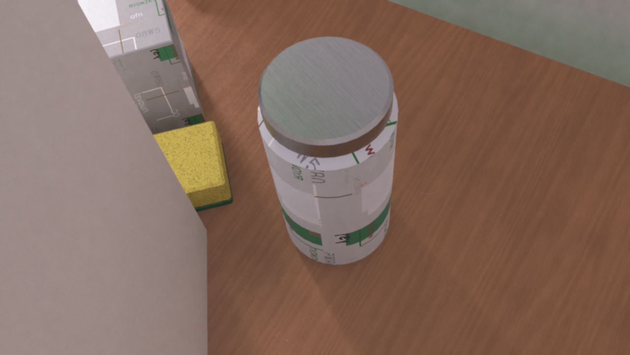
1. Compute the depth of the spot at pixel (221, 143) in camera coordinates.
444 millimeters
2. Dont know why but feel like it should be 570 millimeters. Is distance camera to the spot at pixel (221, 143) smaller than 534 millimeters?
yes
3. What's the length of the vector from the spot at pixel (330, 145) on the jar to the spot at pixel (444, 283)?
164 millimeters
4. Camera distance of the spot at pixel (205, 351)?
374 millimeters
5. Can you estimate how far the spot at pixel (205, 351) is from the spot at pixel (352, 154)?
175 millimeters
